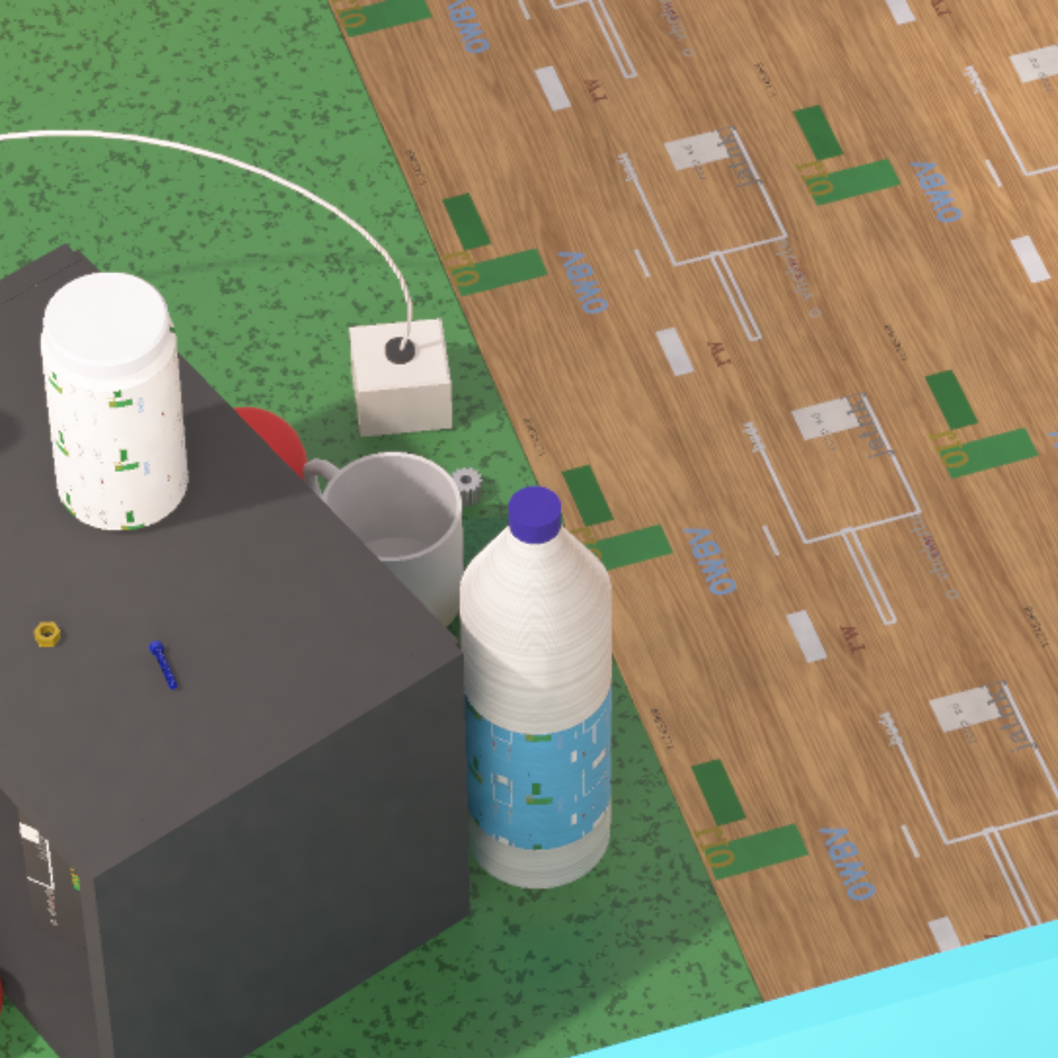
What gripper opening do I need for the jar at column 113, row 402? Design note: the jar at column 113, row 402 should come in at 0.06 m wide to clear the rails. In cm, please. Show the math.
Distance ~ 317.2 cm
Edges: (50, 406), (180, 395)
Apparent size = sqrt((180 - 50)**2 + (406 - 395)**2) = 130 px
Focal length ~ 5630 px
Actual size = distance * apparent size / focal length = 317.2 * 130 / 5630 = 7.3 cm
